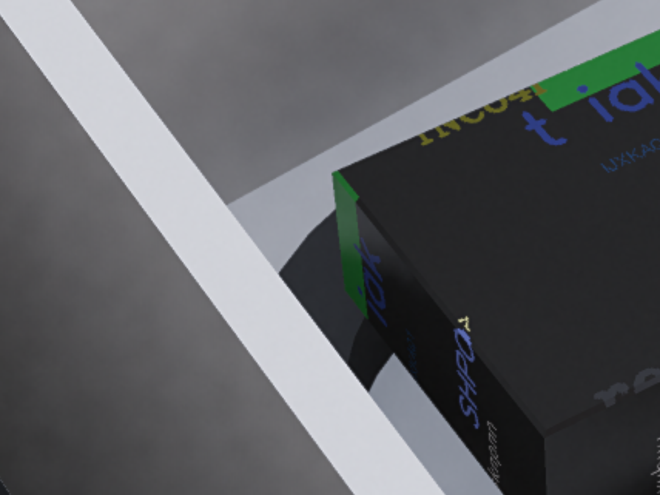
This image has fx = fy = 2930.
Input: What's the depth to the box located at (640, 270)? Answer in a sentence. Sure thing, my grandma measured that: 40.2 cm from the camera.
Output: It's 40.2 cm.
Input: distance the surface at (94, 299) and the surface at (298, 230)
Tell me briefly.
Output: Straight line: 17.2 cm.
